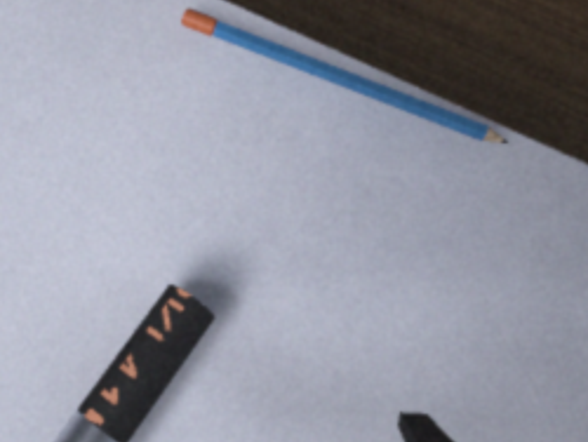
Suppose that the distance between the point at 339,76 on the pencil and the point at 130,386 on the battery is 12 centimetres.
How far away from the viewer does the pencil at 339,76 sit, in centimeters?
22.6 centimetres
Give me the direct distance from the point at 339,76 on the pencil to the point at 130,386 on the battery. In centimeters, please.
12 centimetres
